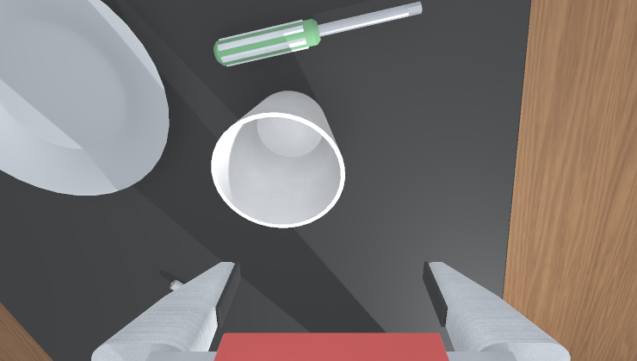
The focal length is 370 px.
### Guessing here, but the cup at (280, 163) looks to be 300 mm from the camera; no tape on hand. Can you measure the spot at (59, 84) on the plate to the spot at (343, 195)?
Approx. 254 mm.

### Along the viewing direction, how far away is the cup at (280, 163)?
Approx. 325 mm.

